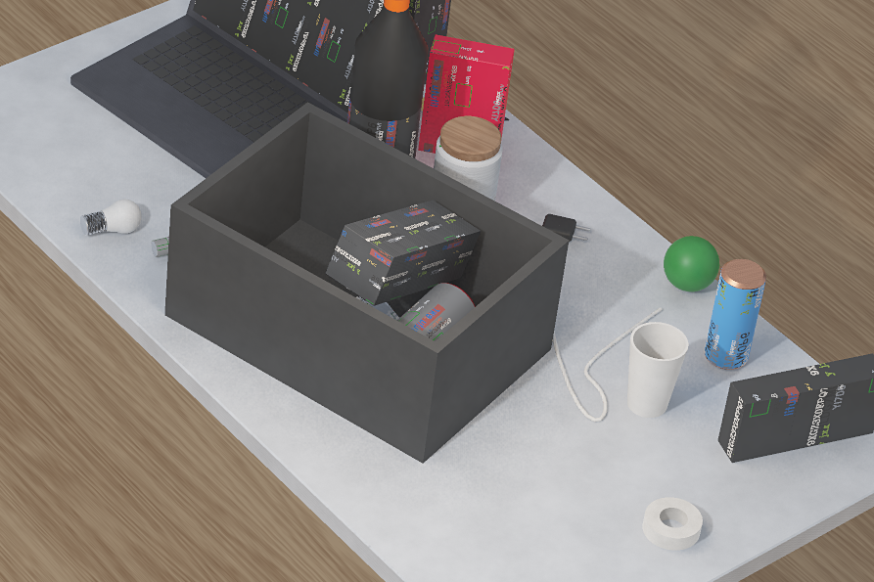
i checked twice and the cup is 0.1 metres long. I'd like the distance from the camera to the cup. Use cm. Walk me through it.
Physical size ~ 10.0 cm (from the question)
Edge pixels: (653, 416), (660, 323)
Size in the image = sqrt((660 - 653)**2 + (416 - 323)**2) = 93 px
Focal length ~ 3260 px
Distance = focal length * physical size / size in the image = 3260 * 10.0 / 93 = 350.5 cm
